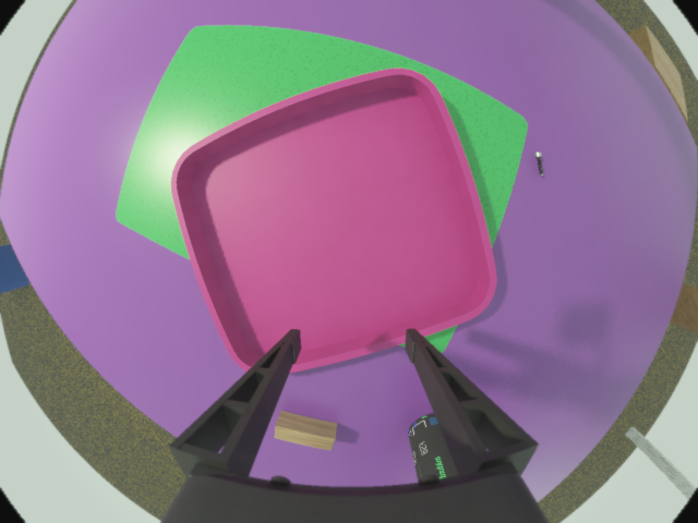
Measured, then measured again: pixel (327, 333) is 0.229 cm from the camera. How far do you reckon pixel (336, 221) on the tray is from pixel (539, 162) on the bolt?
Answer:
Approximately 0.211 m.
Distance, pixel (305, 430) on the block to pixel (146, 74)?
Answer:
I get 0.468 m.
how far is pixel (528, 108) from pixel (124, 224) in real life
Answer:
It comes to 0.47 m.
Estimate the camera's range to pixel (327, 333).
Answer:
About 0.229 m, going by the photo. Is 0.229 cm a typo?
